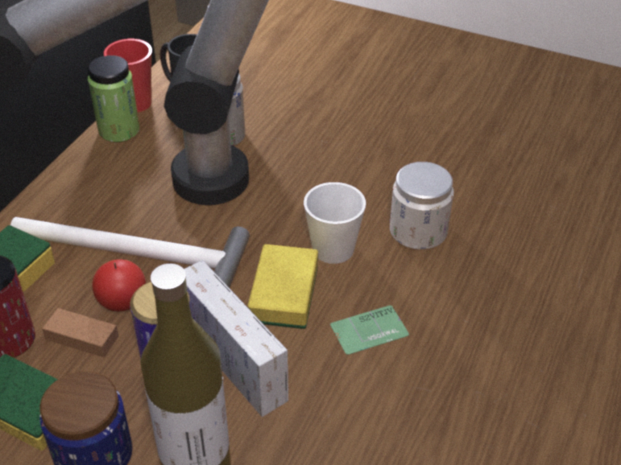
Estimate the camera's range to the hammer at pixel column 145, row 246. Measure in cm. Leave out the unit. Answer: 121.9
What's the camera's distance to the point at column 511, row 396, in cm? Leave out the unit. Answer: 107.4
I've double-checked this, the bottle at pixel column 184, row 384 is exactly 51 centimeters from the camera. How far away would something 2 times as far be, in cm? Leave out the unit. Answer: 102
